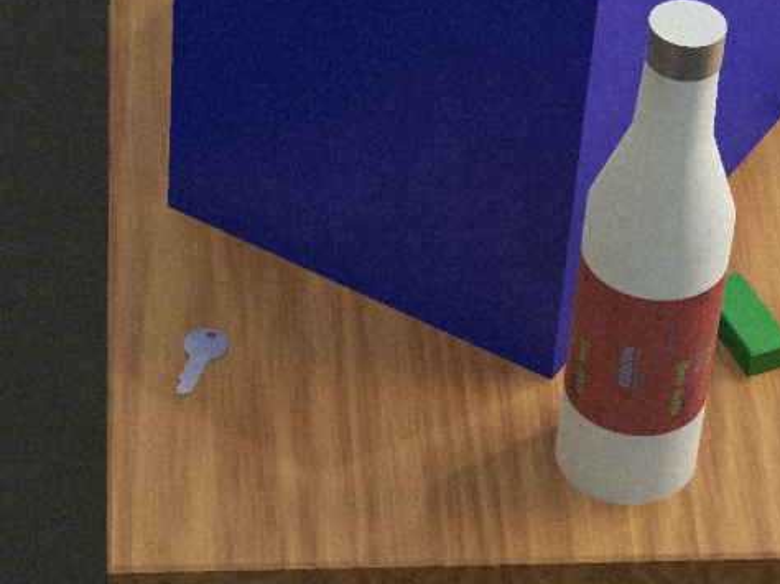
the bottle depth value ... 4.3ft
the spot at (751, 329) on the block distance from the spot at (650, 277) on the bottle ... 0.5ft
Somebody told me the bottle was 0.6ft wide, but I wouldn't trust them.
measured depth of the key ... 4.6ft
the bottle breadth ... 0.2ft
